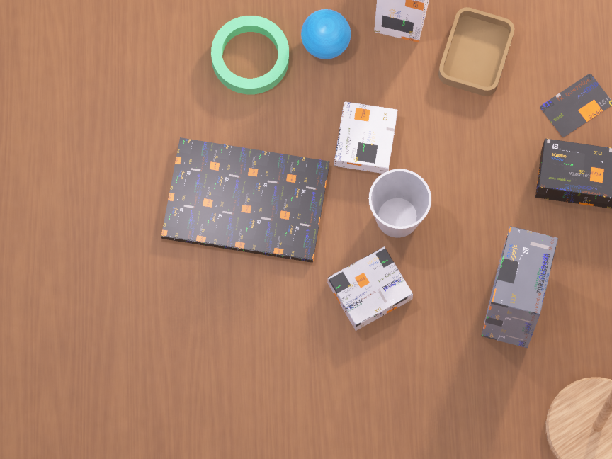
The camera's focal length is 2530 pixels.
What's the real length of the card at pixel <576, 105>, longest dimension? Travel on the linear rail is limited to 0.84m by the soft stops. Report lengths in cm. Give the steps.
Depth ≈ 341.4 cm
Opposite edges: (551, 122), (601, 88)
Apparent size = √((601 - 551)² + (122 - 88)²) = 60 px
Actual size = depth · apparent size / focal length = 341.4 · 60 / 2530 = 8.1 cm
